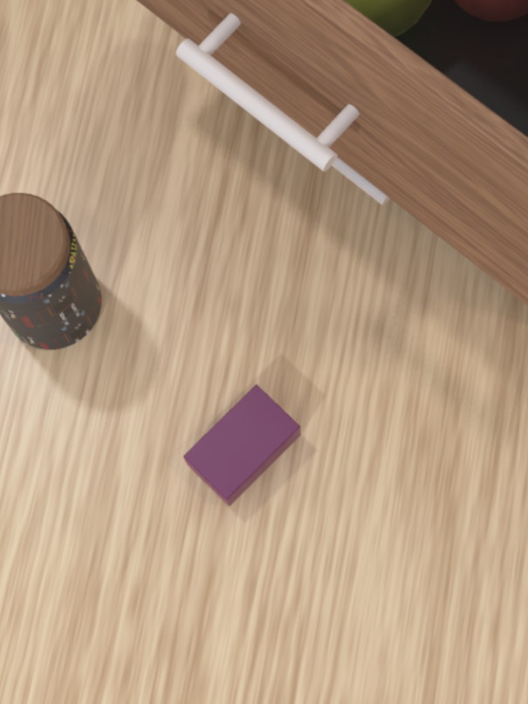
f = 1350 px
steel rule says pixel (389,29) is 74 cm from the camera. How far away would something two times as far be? That comes to 148 cm.
